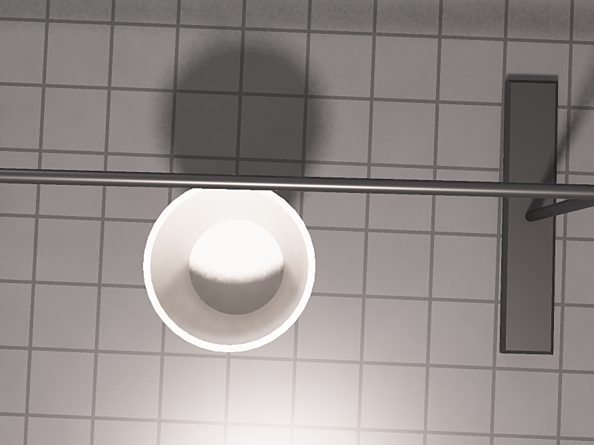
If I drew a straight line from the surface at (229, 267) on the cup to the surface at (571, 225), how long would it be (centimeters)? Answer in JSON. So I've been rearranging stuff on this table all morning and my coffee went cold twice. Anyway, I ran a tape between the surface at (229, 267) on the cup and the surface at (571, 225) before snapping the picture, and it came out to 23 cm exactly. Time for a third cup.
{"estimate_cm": 23}

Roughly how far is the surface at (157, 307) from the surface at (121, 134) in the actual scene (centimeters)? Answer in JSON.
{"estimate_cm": 21.5}

